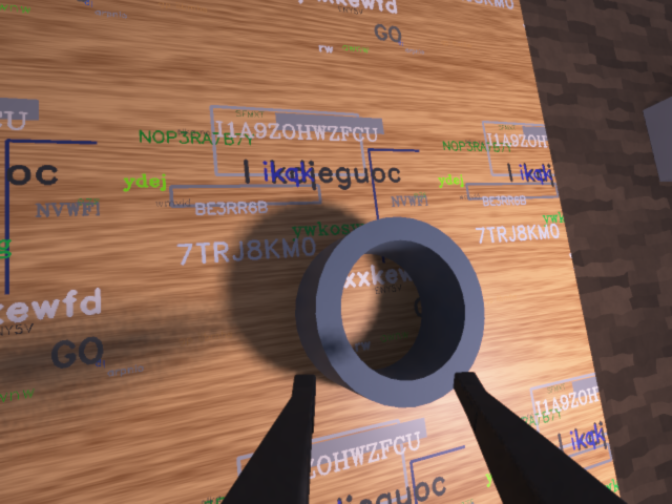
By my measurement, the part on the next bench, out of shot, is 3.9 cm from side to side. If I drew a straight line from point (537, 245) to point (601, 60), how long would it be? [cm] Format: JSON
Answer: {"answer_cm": 176.3}
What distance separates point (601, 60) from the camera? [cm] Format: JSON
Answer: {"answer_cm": 158.3}
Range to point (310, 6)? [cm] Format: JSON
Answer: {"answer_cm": 27.9}
